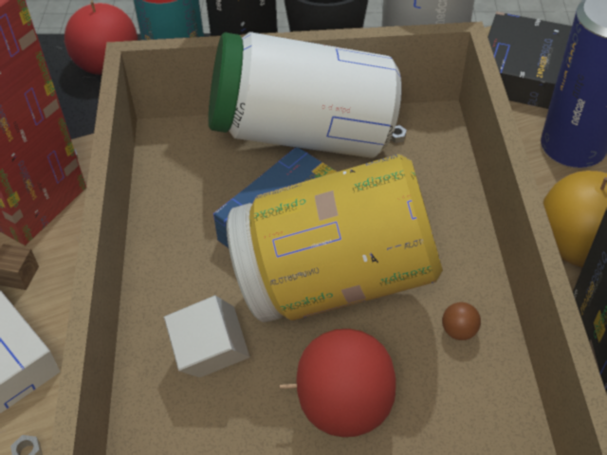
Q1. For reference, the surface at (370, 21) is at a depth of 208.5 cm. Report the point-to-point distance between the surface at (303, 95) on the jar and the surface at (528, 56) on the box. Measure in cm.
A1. Approx. 23.3 centimeters.

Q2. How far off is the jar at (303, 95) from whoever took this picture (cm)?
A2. Approx. 58.4 centimeters.

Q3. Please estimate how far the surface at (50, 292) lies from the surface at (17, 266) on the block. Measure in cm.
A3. Approx. 3 centimeters.

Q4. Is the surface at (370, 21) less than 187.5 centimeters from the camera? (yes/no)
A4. No.

